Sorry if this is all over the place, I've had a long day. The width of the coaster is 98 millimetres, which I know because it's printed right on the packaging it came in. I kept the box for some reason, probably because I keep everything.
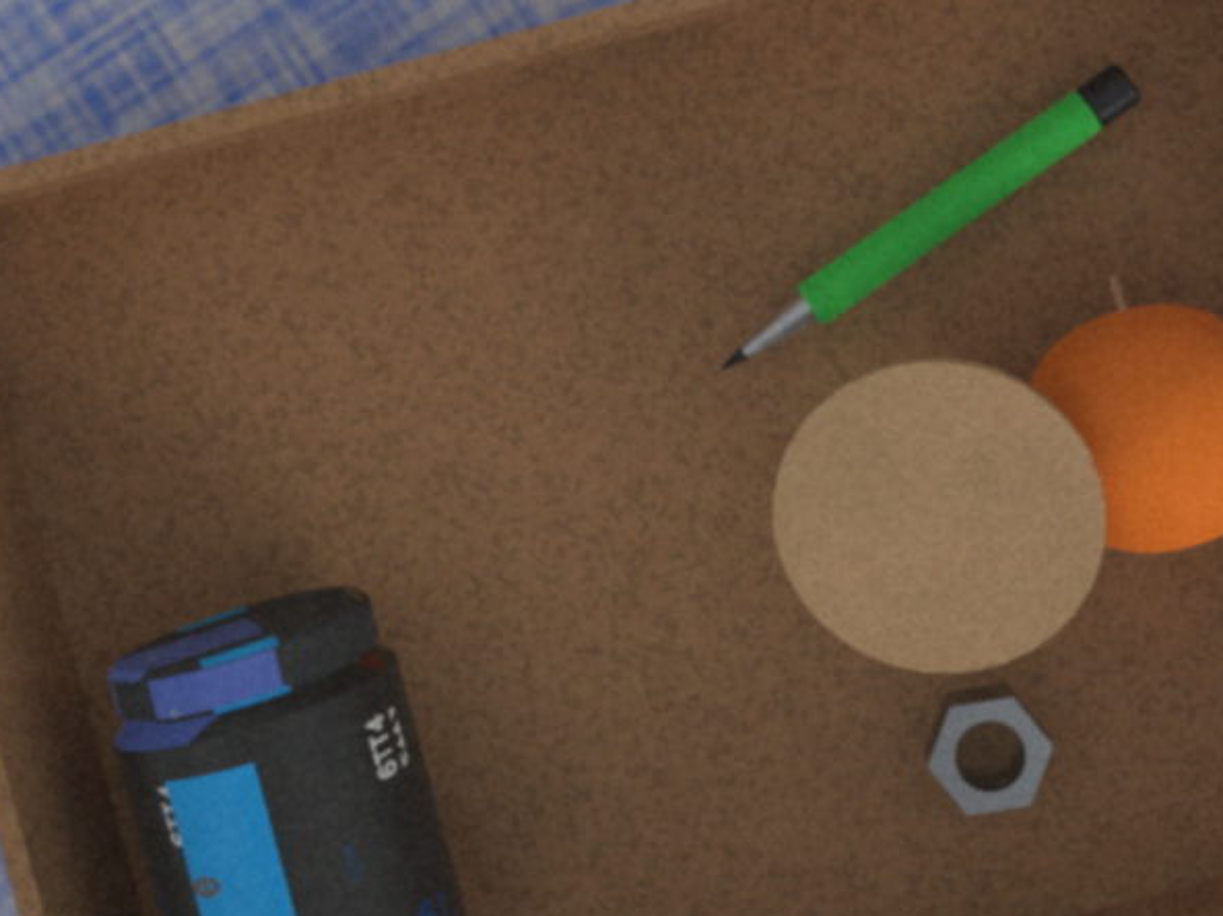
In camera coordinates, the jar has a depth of 662 millimetres.
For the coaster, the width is 98 millimetres.
